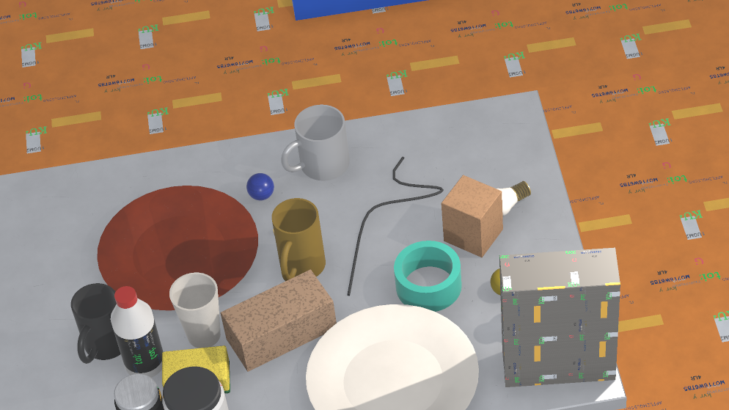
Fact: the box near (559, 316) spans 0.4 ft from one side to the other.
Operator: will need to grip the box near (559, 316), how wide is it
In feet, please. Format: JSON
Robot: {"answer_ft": 0.4}
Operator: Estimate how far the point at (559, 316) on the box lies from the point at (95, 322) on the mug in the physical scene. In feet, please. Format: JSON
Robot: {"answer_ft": 1.7}
